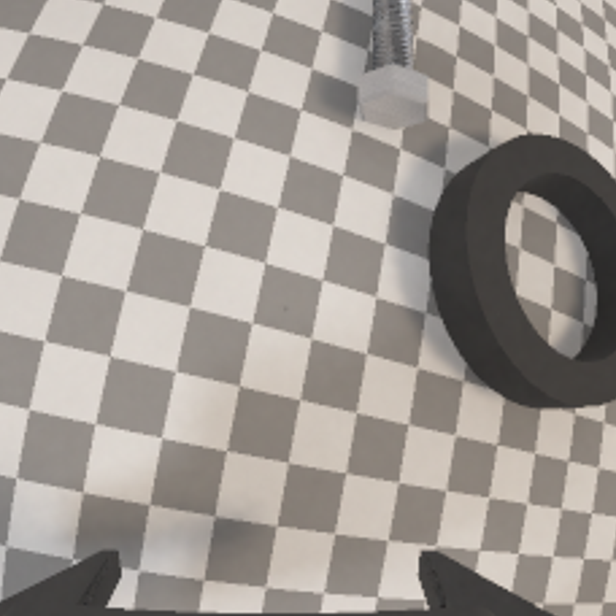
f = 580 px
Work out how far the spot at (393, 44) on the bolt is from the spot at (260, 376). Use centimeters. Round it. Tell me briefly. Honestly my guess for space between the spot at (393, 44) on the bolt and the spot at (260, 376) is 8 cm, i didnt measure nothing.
13 cm or so.
